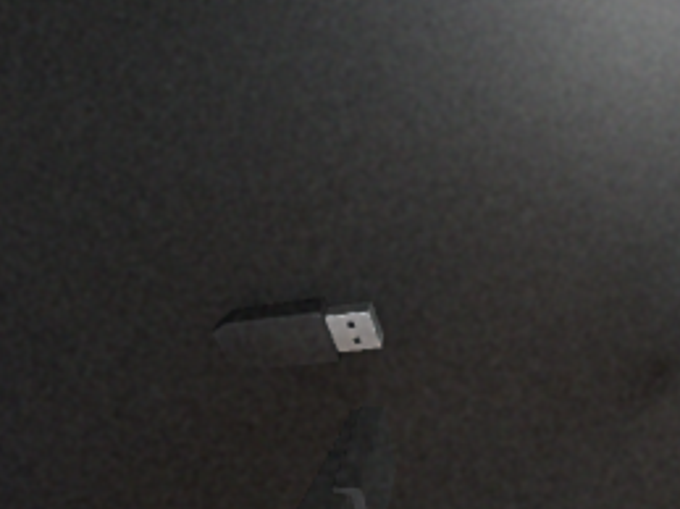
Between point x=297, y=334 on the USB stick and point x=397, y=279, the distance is 3 centimeters.
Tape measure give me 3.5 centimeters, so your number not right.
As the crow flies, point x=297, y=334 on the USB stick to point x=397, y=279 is 3.5 centimeters.
